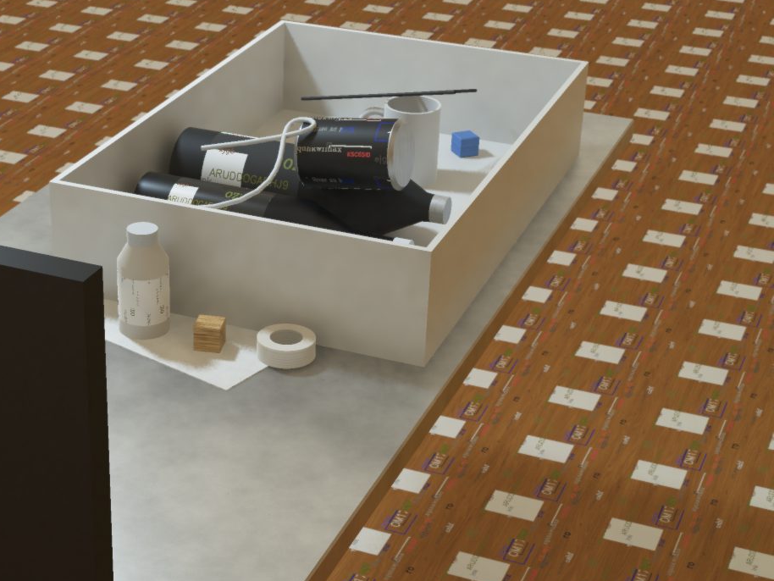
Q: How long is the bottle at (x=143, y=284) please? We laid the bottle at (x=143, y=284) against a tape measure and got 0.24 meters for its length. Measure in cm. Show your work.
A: Physical size ≈ 24.0 cm (as stated)
No estimate is needed, so the answer is 24.0 cm.
